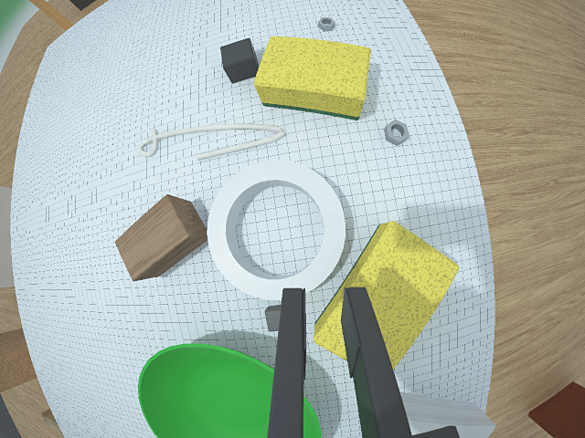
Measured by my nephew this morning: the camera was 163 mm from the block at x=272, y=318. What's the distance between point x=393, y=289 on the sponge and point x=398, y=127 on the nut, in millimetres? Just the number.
118
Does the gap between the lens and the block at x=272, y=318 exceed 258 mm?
No.
